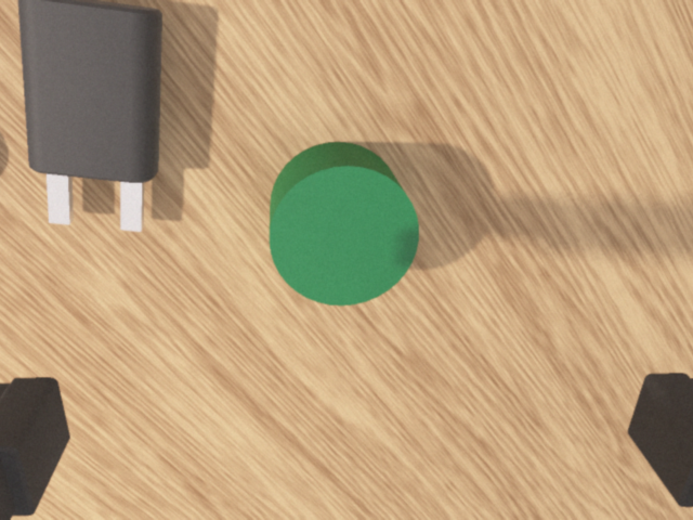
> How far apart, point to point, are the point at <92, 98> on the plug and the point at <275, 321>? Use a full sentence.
As the crow flies, the point at <92, 98> on the plug to the point at <275, 321> is 99 millimeters.
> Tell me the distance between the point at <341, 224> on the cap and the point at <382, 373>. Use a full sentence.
Measured point to point, the point at <341, 224> on the cap and the point at <382, 373> are 82 millimeters apart.
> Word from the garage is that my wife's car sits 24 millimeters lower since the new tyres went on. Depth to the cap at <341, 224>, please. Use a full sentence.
The cap at <341, 224> is at a depth of 172 millimeters.
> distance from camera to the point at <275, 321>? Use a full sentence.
The point at <275, 321> has a depth from the camera of 217 millimeters.
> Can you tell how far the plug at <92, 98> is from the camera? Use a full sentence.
The z-distance from the camera to the plug at <92, 98> is 160 millimeters.
